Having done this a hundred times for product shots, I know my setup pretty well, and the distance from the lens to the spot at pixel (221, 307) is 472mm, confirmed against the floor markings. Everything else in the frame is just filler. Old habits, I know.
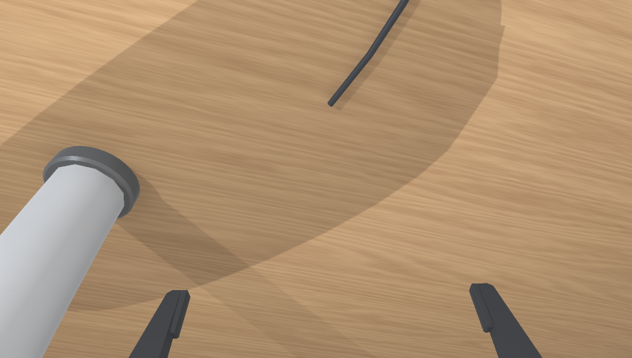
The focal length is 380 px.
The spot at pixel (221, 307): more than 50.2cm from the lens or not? no
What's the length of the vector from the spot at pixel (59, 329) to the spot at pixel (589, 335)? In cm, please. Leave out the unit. 70.3
